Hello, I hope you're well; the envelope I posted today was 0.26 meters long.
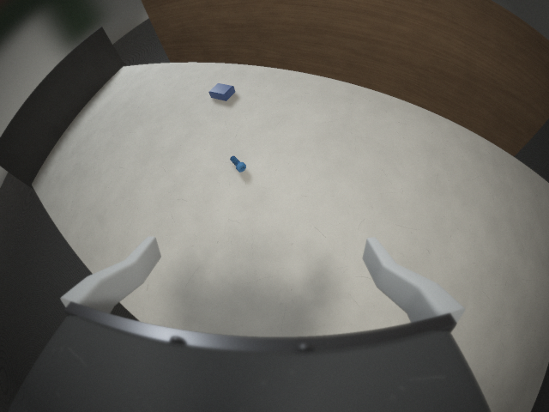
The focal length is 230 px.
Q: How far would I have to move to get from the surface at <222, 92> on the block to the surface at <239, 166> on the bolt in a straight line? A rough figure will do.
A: About 0.2 meters
